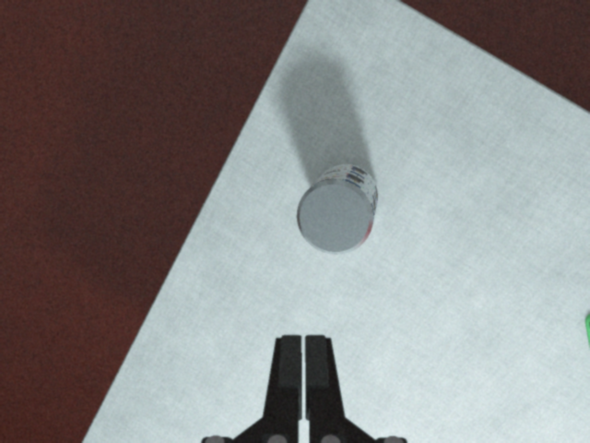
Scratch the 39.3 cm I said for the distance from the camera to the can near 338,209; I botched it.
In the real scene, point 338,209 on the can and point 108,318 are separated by 123.5 cm, point to point.
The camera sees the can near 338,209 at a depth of 44 cm.
